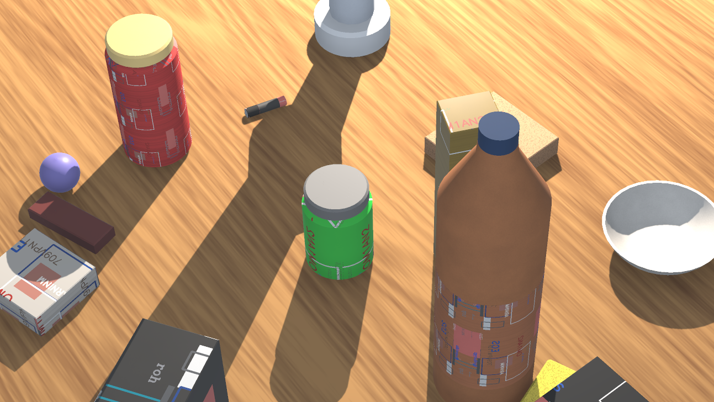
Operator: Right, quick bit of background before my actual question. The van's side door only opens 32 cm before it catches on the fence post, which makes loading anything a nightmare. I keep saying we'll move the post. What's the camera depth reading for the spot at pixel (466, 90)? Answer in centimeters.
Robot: Looks like 154 cm.
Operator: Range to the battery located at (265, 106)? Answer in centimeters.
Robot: It's about 152 cm away.
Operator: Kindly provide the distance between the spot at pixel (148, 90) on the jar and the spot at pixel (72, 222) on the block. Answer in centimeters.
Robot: Approximately 15 cm.
